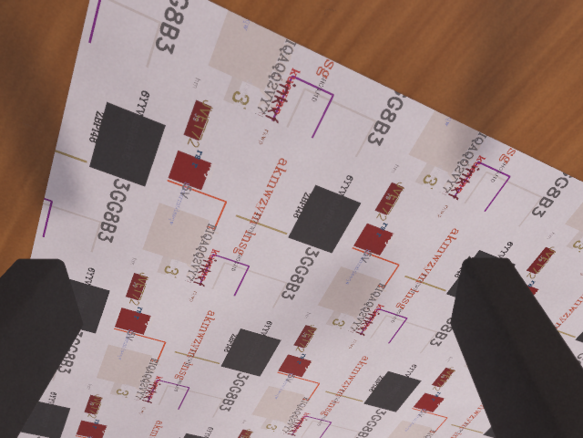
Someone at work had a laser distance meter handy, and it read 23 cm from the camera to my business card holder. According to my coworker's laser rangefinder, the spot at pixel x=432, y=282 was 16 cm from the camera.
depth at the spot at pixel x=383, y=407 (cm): 19.2
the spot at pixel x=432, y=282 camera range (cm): 16
